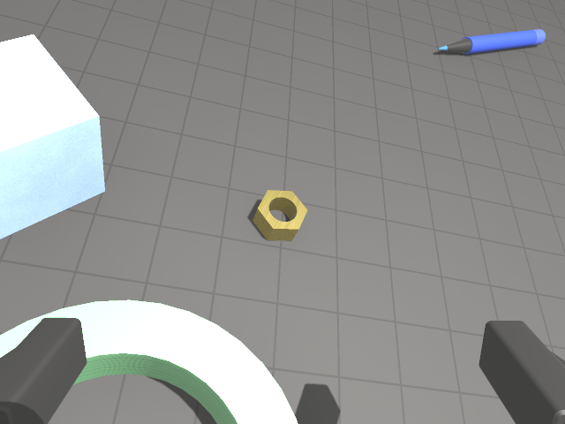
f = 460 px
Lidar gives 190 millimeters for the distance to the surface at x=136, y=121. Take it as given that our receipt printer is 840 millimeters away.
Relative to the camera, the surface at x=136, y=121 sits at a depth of 190 millimeters.
